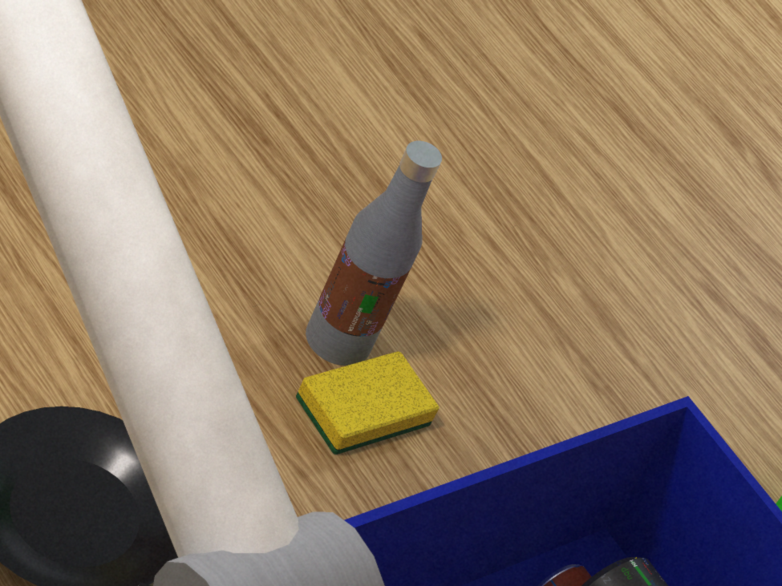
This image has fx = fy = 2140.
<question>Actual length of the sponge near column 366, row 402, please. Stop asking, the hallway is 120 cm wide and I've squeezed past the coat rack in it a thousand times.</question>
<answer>Roughly 11 cm</answer>
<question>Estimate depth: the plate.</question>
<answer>Roughly 166 cm</answer>
